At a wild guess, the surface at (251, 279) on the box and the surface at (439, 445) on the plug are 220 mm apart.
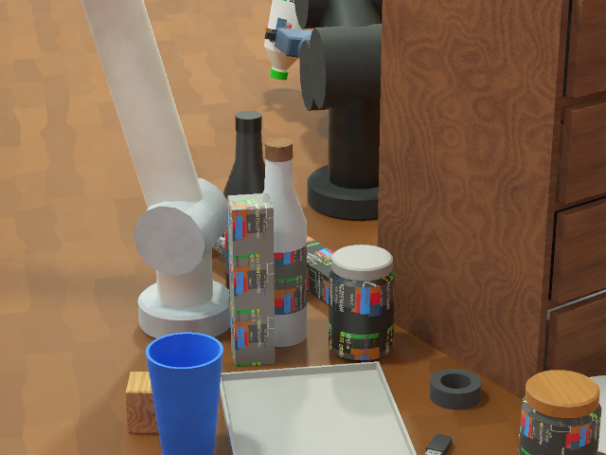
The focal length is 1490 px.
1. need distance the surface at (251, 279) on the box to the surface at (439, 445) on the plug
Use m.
0.28 meters.
